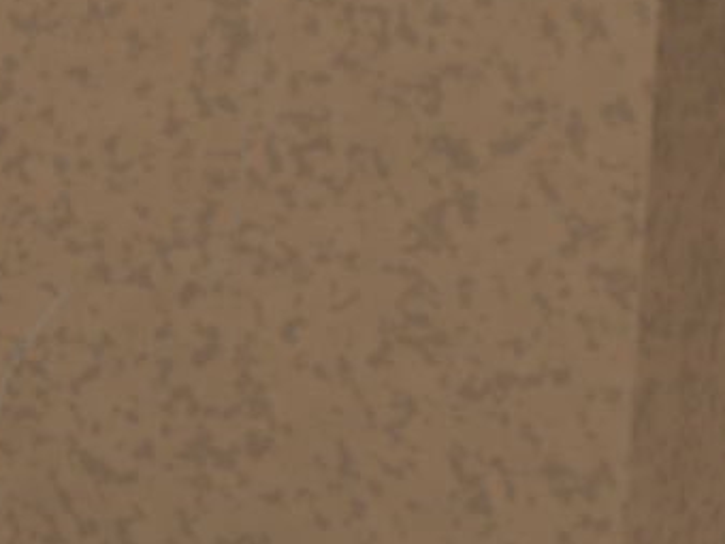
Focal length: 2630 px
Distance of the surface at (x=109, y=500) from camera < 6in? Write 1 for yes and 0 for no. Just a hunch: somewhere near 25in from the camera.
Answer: 0
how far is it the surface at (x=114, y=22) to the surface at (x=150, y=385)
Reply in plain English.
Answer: A string stretched from the surface at (x=114, y=22) to the surface at (x=150, y=385) would measure 1in.
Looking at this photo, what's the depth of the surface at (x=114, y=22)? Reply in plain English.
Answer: In camera coordinates, the surface at (x=114, y=22) has a depth of 8in.
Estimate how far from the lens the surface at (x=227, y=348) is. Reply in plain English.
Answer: Relative to the camera, the surface at (x=227, y=348) sits at a depth of 8in.
